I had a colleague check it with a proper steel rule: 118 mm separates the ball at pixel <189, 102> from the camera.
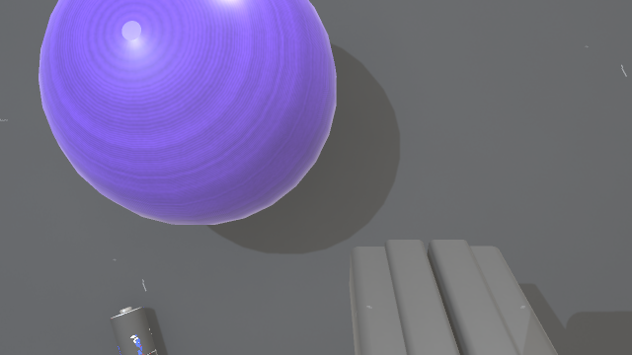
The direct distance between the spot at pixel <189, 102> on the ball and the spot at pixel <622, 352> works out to 199 mm.
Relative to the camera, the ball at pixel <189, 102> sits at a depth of 118 mm.
